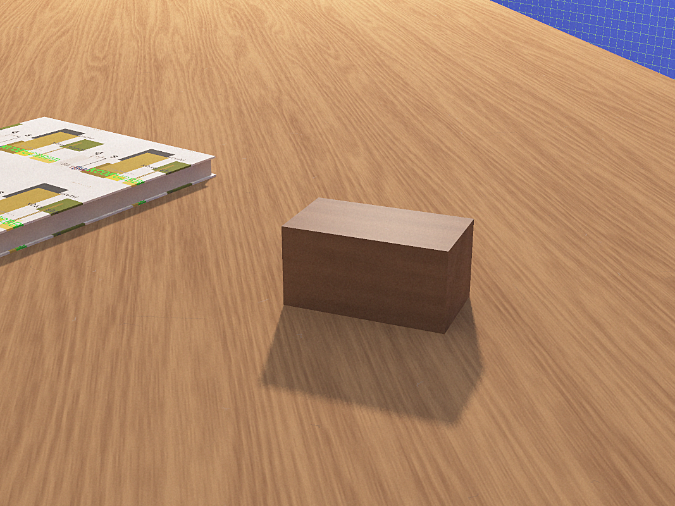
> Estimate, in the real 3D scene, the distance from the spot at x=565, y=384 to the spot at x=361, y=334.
75mm
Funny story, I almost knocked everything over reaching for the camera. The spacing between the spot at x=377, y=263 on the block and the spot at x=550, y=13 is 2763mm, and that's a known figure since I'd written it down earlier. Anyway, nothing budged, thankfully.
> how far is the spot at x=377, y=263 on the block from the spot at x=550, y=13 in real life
2763mm
